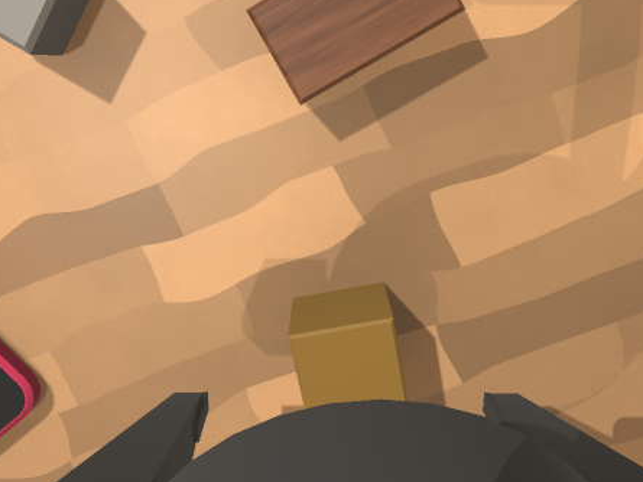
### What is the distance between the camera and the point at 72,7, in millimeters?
165

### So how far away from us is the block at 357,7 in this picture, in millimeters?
155

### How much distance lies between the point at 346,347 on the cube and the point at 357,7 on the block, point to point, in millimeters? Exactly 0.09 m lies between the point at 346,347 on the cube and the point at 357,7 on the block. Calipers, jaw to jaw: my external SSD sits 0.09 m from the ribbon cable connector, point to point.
90

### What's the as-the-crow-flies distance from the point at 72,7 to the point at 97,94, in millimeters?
26

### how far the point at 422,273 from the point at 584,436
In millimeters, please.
74

